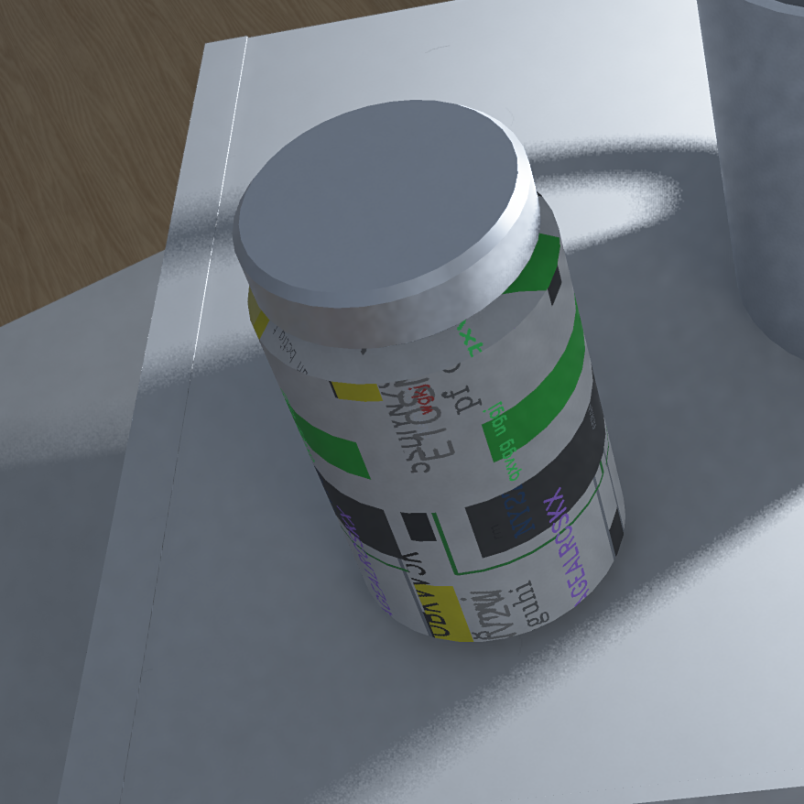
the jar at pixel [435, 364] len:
122 millimeters
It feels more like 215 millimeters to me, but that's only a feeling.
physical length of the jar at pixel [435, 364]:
122 millimeters
